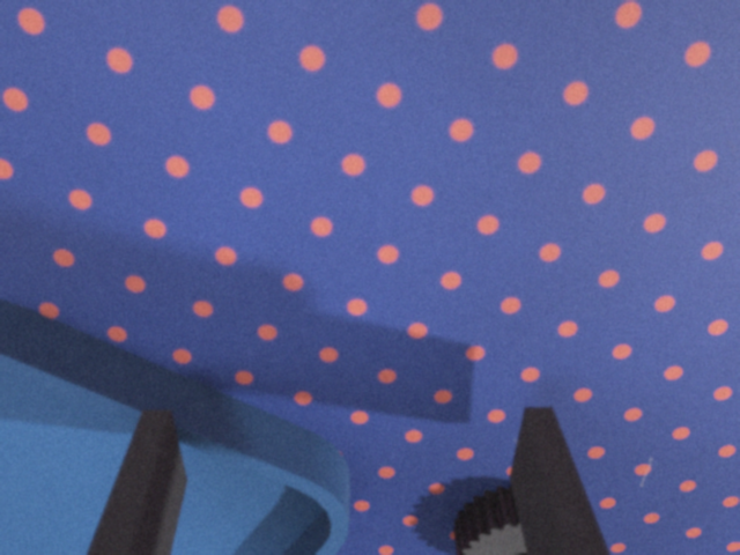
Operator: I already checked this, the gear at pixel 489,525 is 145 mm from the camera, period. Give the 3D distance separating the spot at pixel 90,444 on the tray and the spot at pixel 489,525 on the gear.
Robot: 85 mm.
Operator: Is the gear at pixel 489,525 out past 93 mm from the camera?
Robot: Yes.
